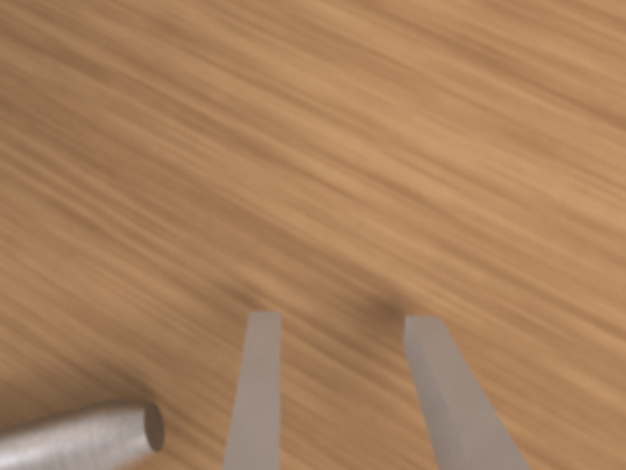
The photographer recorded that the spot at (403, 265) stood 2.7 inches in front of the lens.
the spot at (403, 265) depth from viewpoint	2.7 inches
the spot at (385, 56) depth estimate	2.7 inches
